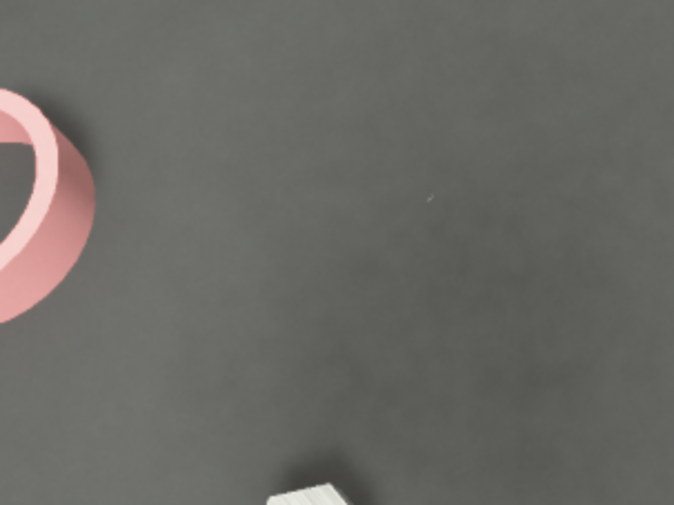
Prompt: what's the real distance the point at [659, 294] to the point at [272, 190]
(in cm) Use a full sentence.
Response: From the point at [659, 294] to the point at [272, 190] it is 14.4 cm.

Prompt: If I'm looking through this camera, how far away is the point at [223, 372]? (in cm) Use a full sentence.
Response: The depth of the point at [223, 372] is 23 cm.

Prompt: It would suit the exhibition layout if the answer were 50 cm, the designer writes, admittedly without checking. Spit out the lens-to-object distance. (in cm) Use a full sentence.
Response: The point at [223, 372] has a depth from the camera of 23 cm.

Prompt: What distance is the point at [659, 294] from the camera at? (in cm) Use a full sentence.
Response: In camera coordinates, the point at [659, 294] has a depth of 21 cm.

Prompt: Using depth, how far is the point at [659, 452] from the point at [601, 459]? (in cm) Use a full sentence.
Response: The straight-line distance between the point at [659, 452] and the point at [601, 459] is 1.7 cm.

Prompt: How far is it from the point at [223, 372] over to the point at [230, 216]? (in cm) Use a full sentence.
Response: In the real scene, the point at [223, 372] and the point at [230, 216] are separated by 6.1 cm, point to point.

